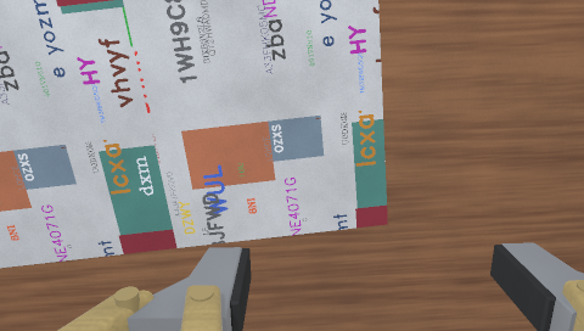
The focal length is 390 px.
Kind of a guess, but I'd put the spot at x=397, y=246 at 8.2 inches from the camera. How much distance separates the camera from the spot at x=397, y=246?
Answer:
About 9.2 inches.
